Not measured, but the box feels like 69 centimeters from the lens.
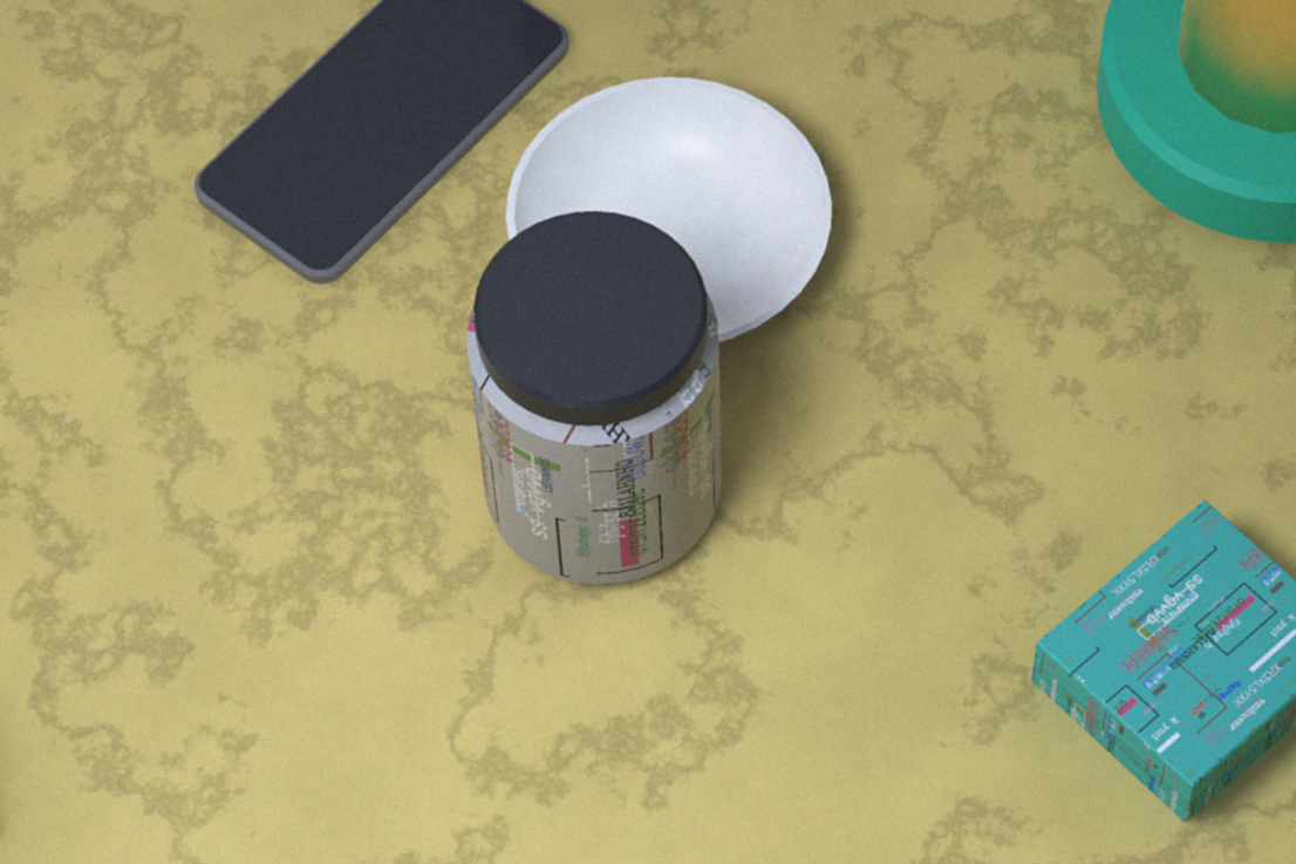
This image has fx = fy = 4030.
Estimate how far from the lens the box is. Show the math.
Physical size ~ 8.9 cm
Edge pixels: (1099, 742), (1288, 574)
Size in pixels = sqrt((1288 - 1099)**2 + (742 - 574)**2) = 253 px
Depth = focal length * physical size / size in pixels = 4030 * 8.9 / 253 = 141.8 cm
